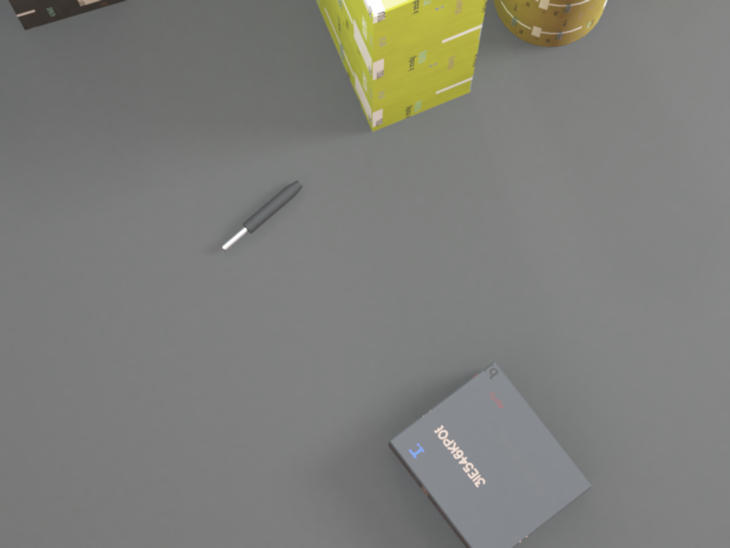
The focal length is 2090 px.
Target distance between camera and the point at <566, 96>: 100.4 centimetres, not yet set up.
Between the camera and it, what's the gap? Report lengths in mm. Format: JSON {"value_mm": 1208}
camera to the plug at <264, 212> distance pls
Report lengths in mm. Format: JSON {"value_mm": 1188}
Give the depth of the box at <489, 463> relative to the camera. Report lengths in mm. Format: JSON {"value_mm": 1142}
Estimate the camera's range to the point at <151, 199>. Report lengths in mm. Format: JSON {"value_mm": 1197}
